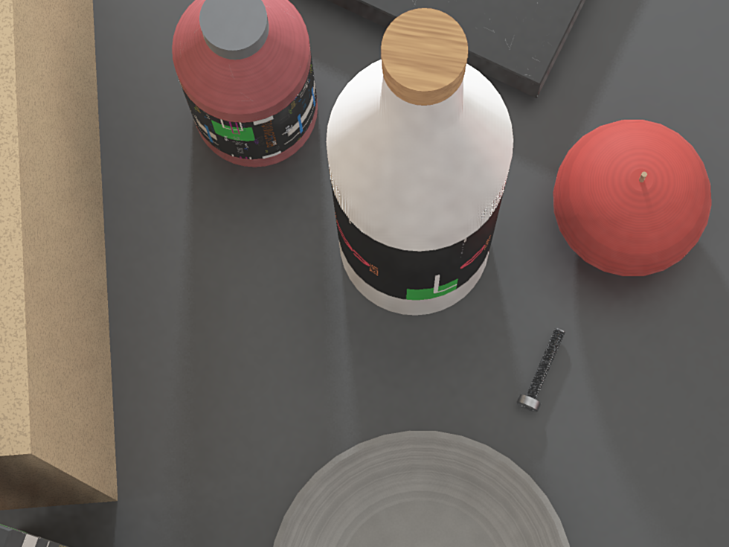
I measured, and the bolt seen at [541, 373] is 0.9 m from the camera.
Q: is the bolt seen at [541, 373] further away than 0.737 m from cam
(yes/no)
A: yes
